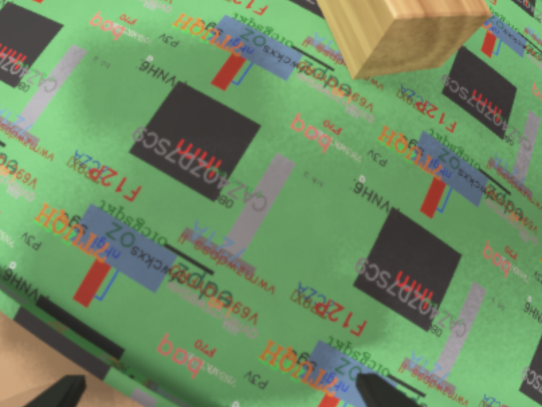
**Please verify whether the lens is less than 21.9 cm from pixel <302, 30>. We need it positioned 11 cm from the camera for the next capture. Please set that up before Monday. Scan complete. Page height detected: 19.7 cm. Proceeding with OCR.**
Yes.

